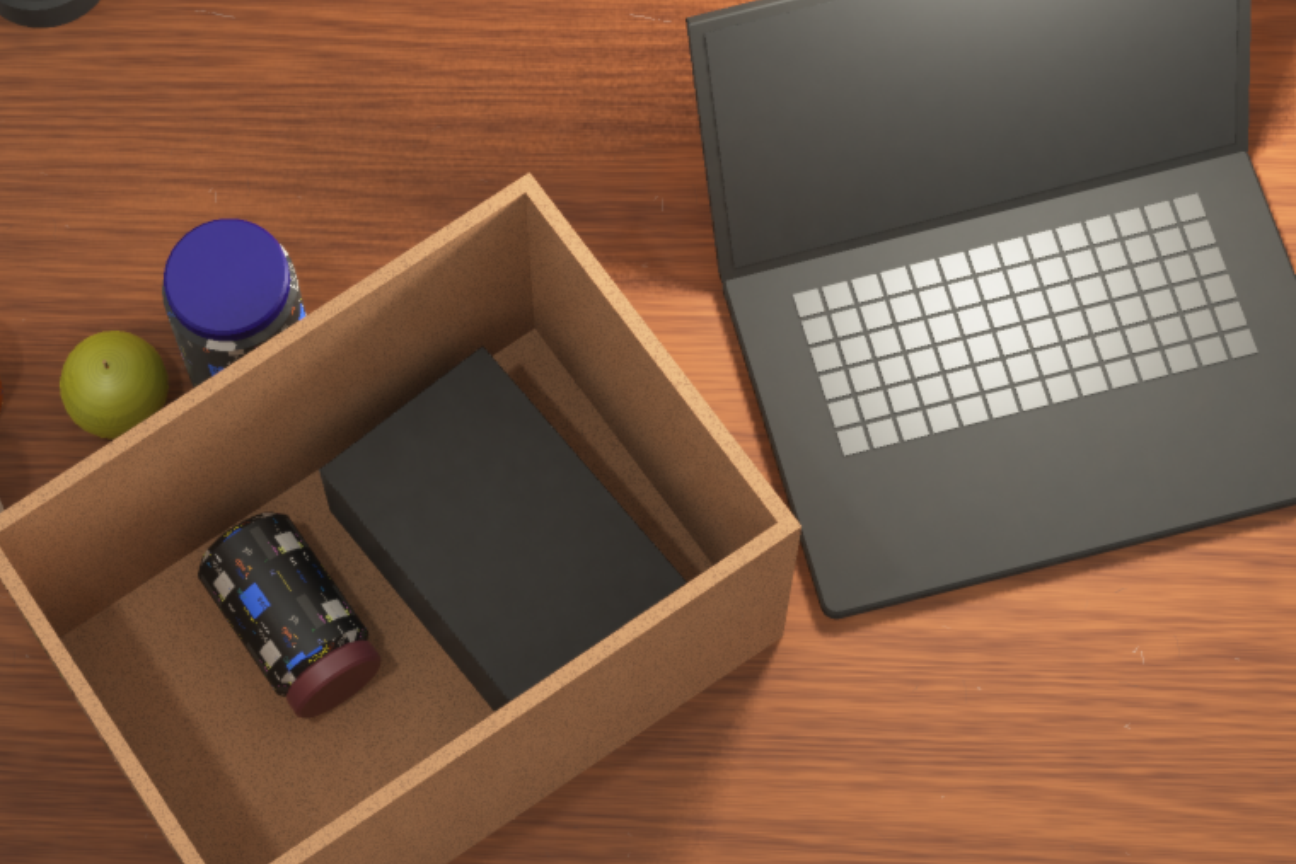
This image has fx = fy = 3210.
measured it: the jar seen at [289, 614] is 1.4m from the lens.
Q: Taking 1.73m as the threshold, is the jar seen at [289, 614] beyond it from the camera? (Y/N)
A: N
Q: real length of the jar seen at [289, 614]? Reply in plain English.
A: The true length of the jar seen at [289, 614], not its pixel size, is 0.09m.
